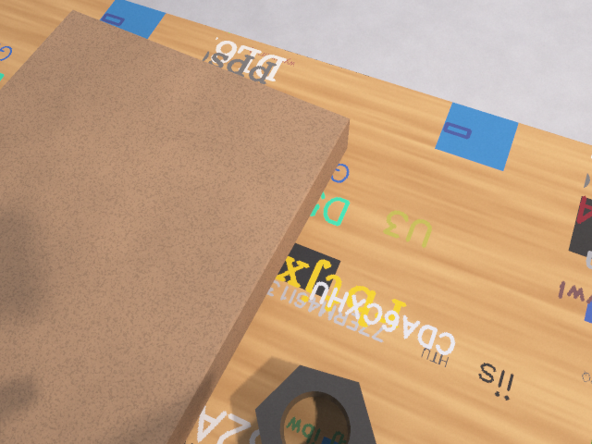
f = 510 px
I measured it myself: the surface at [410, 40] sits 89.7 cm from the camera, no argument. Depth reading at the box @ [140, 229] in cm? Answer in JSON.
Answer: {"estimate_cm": 16.9}
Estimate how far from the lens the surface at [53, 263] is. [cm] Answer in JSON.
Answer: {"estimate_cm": 16.5}
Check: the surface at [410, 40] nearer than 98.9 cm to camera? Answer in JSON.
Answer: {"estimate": true}
